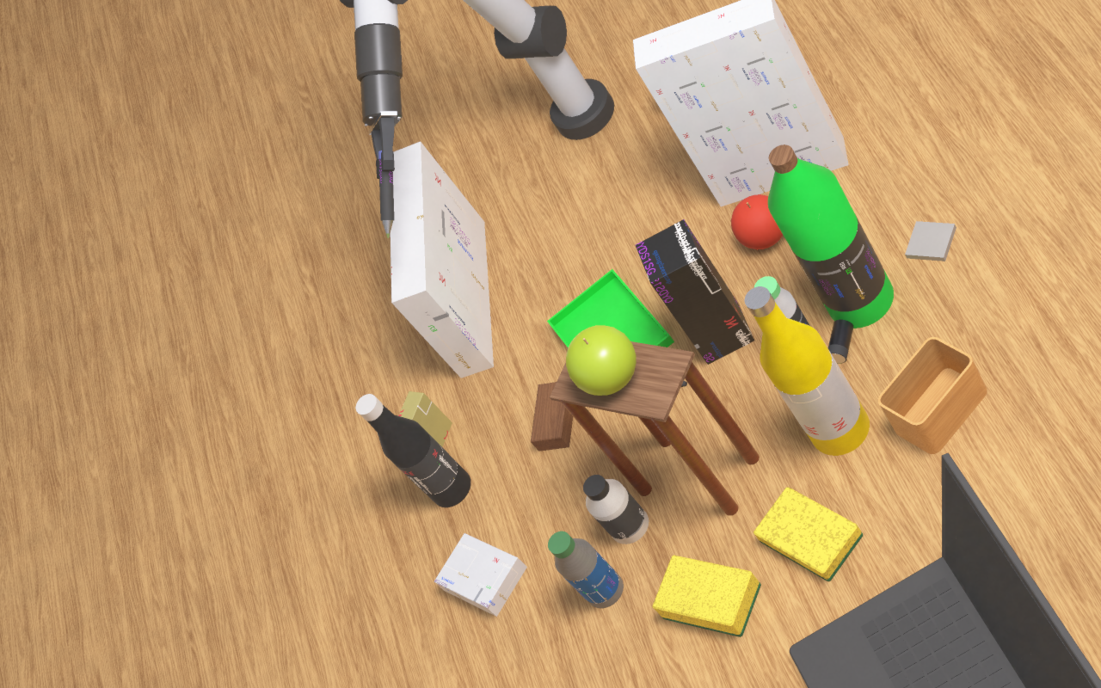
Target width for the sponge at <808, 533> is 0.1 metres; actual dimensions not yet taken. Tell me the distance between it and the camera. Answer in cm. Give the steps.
Real size: about 7.6 cm
Edge pixels: (792, 561), (824, 506)
Size in the image = sqrt((824 - 792)^2 + (561 - 506)^2) = 64 px
Focal length: about 1760 px
Distance from the camera = focal length * real size / size in the image = 1760 * 7.6 / 64 = 209.0 cm
